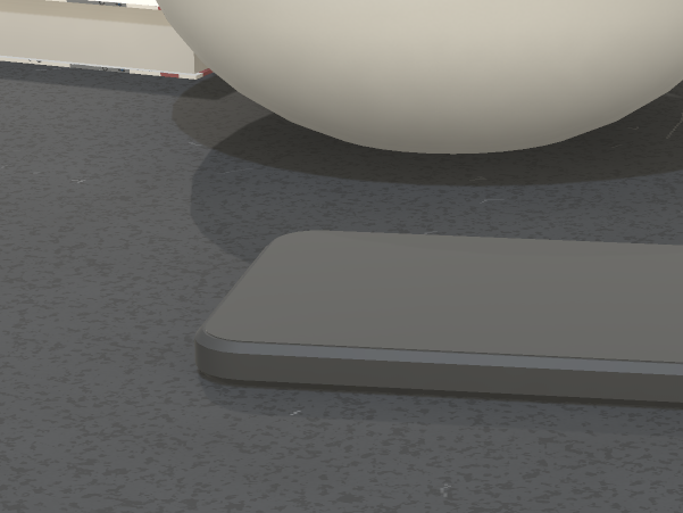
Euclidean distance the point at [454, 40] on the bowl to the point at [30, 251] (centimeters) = 10
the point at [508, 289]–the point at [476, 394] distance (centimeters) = 4
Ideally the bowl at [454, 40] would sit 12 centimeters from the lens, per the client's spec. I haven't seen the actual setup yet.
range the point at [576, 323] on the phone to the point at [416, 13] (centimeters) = 12
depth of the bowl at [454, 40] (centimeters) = 57
